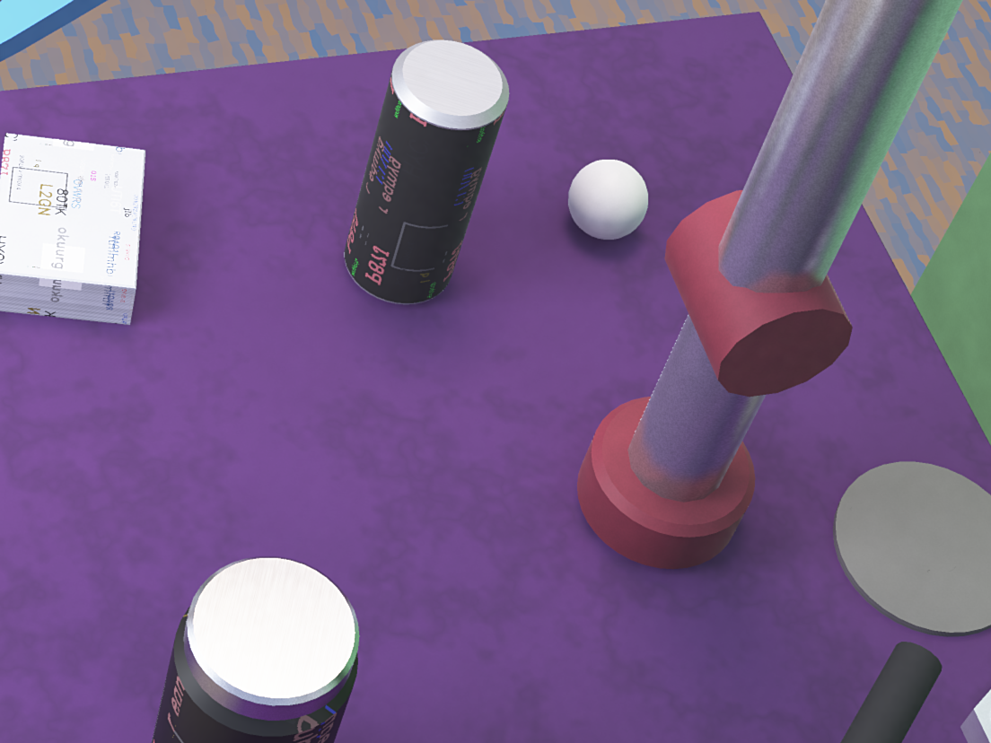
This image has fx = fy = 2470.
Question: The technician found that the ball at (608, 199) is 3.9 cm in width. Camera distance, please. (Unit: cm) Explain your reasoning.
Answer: Real size = 3.9 cm (given)
Opposite edges: (568, 199), (647, 199)
Size in pixels = 647 - 568 = 79 px
Distance from the camera = focal length · real size / size in pixels = 2470 · 3.9 / 79 = 121.9 cm
